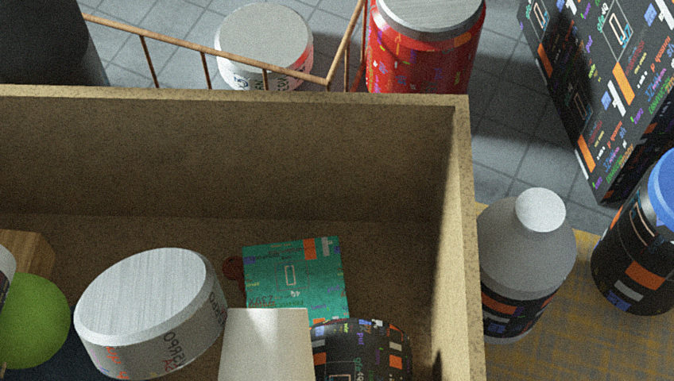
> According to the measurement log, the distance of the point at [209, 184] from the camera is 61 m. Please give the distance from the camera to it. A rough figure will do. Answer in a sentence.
That 61 m doesn't fit this picture. I'd estimate 61 centimeters.
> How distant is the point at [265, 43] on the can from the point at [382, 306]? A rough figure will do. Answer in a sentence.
I get 25 centimeters.
